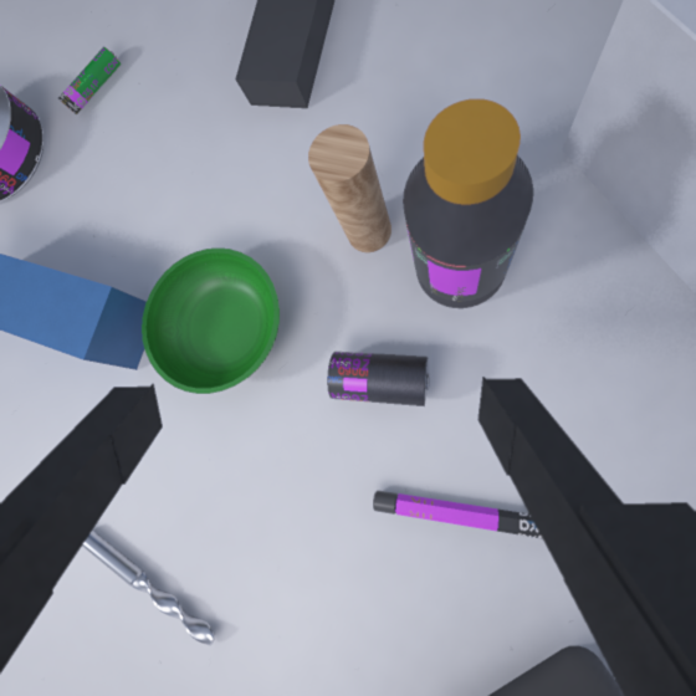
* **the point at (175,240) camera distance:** 0.3 meters
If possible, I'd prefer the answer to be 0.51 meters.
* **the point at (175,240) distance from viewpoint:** 0.3 meters
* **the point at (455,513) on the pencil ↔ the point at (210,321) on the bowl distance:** 0.18 meters
